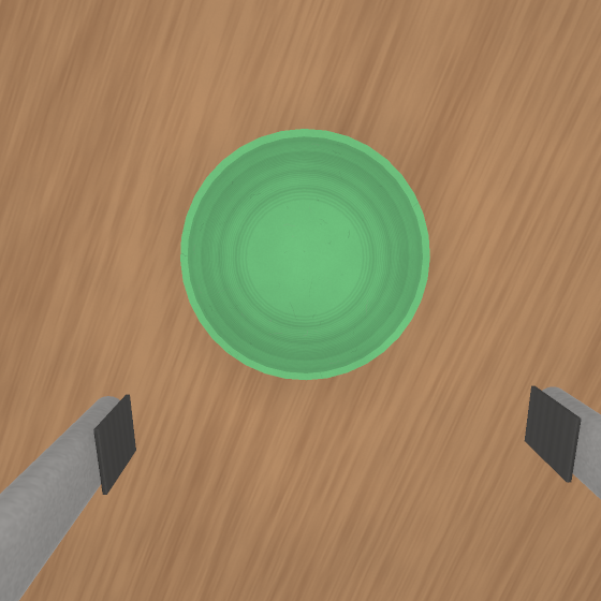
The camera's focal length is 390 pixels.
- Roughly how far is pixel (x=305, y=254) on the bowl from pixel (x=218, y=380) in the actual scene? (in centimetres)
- About 7.6 cm.
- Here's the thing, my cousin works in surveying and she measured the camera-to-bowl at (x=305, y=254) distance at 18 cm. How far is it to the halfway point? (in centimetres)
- 9 cm.
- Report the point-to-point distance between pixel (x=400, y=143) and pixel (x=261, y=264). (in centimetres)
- About 8.4 cm.
